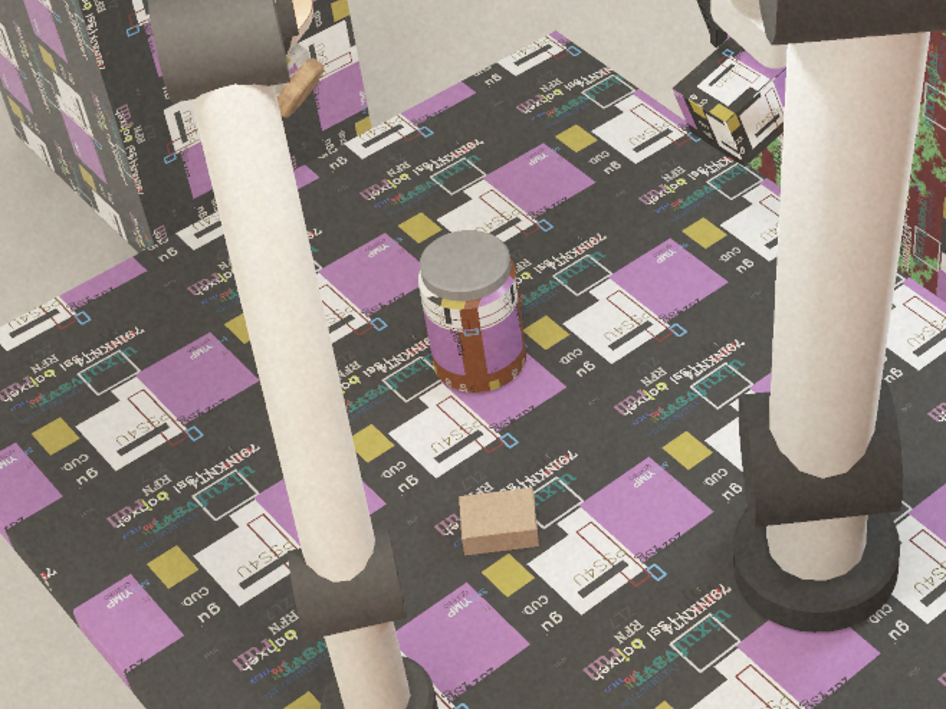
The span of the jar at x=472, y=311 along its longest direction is 0.15 m.
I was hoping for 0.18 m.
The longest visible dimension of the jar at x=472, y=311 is 0.15 m.
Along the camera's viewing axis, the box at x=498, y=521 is 1.62 m out.
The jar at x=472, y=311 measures 0.08 m across.
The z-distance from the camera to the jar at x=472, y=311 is 1.68 m.
